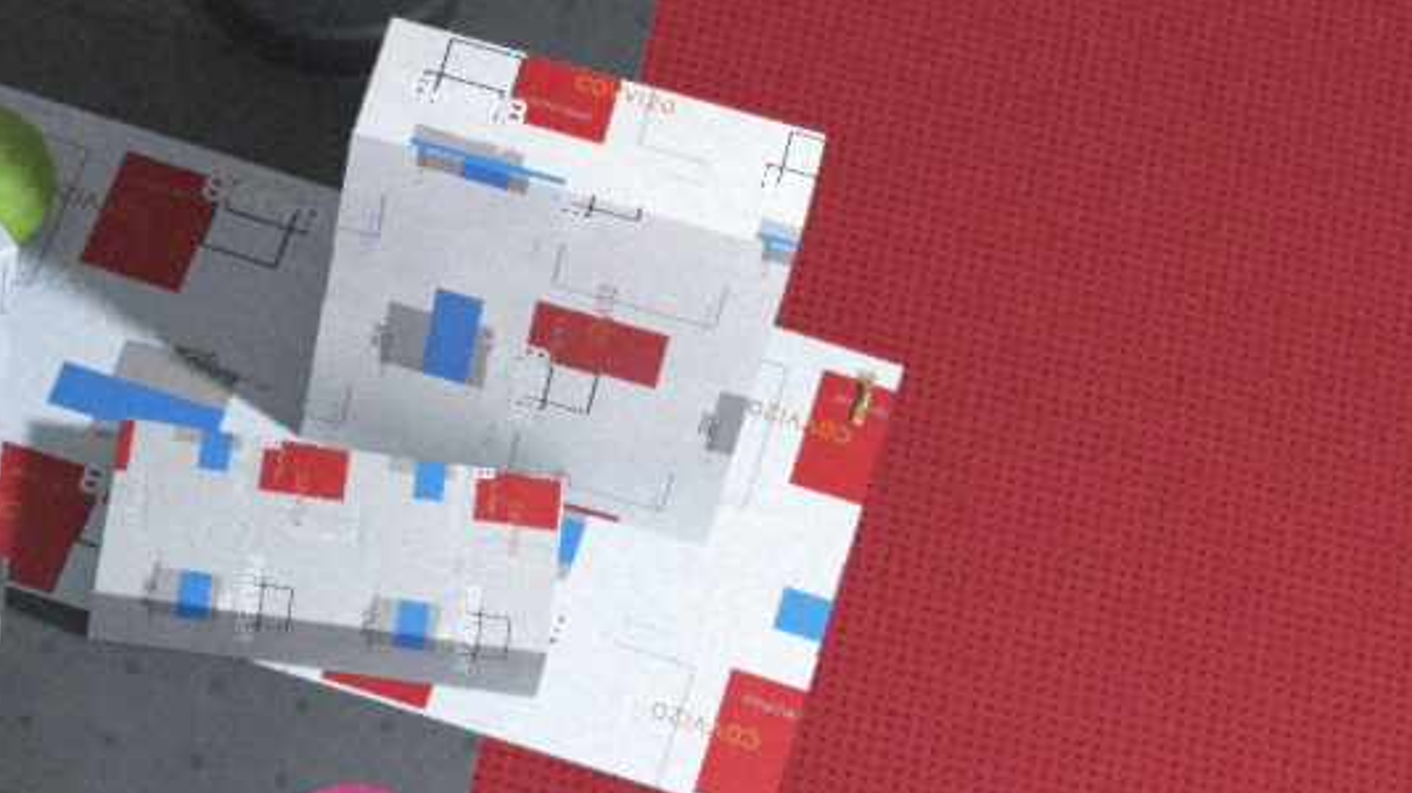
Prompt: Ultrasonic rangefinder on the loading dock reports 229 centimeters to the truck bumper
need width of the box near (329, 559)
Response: Approximately 9 centimeters.

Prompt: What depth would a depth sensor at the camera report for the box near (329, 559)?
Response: Approximately 197 centimeters.

